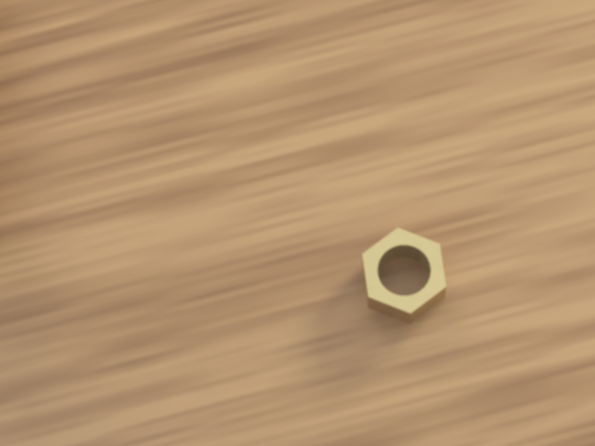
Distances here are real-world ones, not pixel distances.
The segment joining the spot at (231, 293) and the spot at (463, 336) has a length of 1.5 inches.
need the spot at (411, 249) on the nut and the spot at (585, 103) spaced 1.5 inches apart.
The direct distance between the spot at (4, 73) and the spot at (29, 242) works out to 1.2 inches.
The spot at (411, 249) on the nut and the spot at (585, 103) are 1.6 inches apart.
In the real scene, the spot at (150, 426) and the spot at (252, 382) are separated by 0.7 inches, point to point.
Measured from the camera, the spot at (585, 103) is 19.3 inches away.
